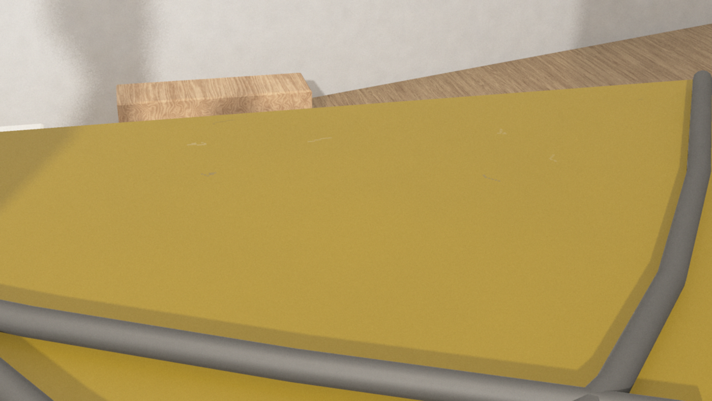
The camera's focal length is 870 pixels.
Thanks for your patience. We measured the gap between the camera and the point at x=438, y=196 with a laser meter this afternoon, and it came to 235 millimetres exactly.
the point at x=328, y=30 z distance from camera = 2708 millimetres
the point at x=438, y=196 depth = 235 millimetres
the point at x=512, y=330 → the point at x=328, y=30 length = 2590 millimetres
